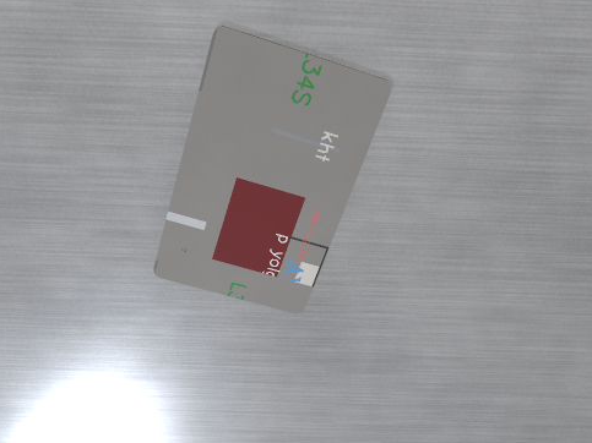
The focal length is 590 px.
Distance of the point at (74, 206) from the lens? The camera is 19.1 centimeters from the point at (74, 206).
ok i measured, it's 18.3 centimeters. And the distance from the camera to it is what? The answer is 18.3 centimeters.
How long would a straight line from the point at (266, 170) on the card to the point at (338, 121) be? I get 2.6 centimeters.
